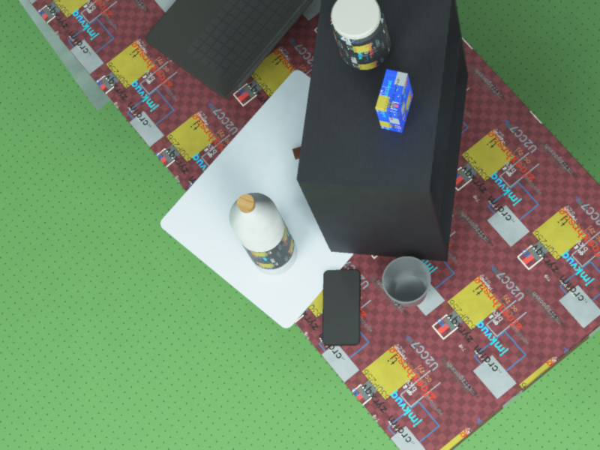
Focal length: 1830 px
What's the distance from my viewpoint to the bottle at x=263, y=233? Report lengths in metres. 3.24
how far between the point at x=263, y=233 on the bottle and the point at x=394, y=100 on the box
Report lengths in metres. 0.4
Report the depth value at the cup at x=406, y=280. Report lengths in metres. 3.41
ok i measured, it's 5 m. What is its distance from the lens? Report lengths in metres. 5
